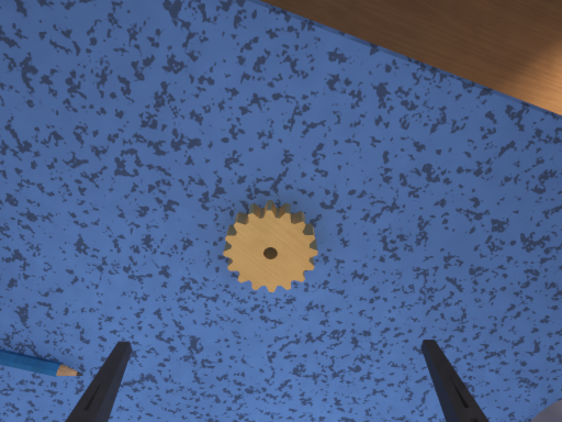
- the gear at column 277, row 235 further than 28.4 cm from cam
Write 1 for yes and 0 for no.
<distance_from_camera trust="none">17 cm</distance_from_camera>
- 0
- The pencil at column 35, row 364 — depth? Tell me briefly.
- In camera coordinates, the pencil at column 35, row 364 has a depth of 26.5 cm.
